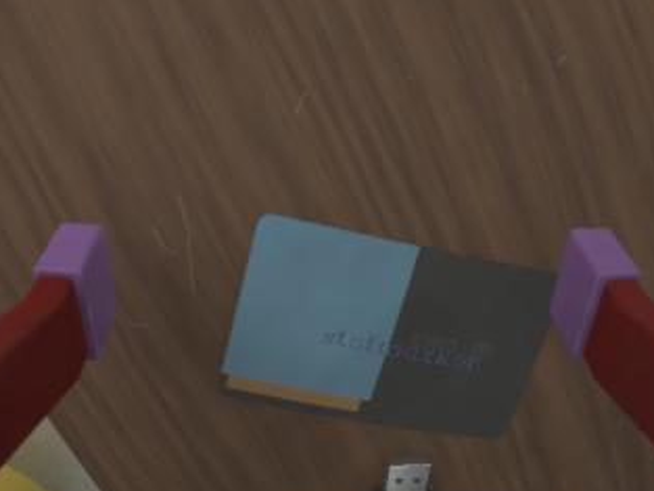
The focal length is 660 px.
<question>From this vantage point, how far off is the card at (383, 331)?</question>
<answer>about 17.5 cm</answer>
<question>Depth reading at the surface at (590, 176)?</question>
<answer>about 16.8 cm</answer>
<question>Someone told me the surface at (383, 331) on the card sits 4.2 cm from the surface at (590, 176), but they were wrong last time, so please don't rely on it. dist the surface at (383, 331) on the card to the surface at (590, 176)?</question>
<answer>about 6.9 cm</answer>
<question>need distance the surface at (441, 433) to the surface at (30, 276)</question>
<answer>about 12.4 cm</answer>
